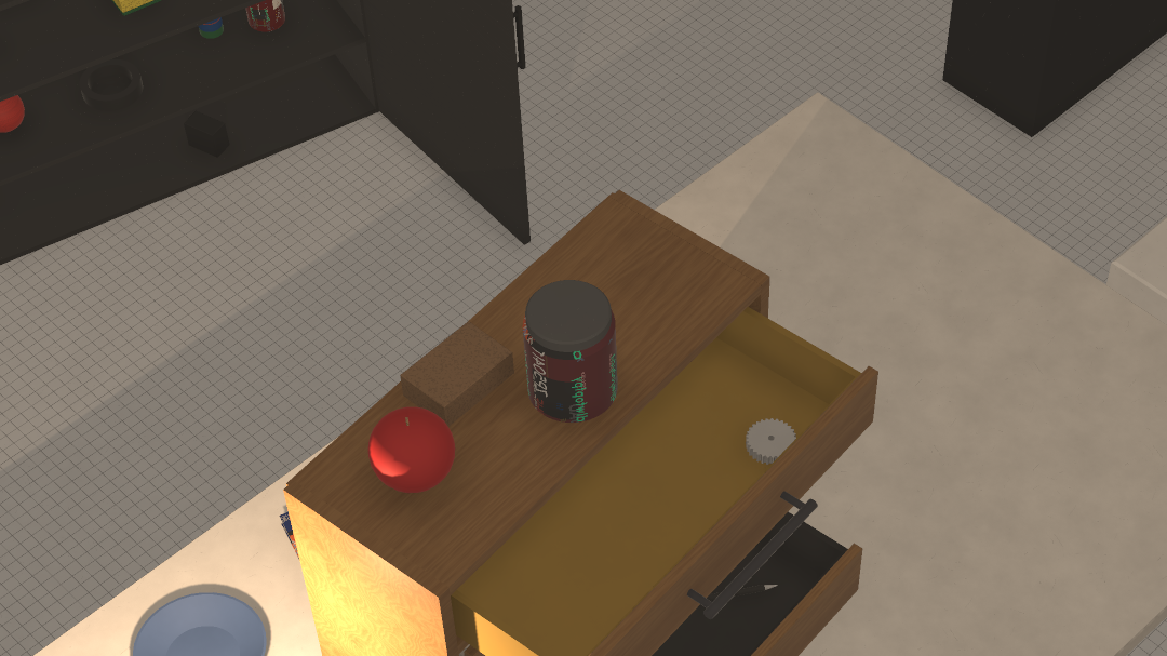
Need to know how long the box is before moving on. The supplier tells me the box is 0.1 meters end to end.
You said it's 0.1 meters.

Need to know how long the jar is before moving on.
It's 0.14 meters long.

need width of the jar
0.08 meters wide.

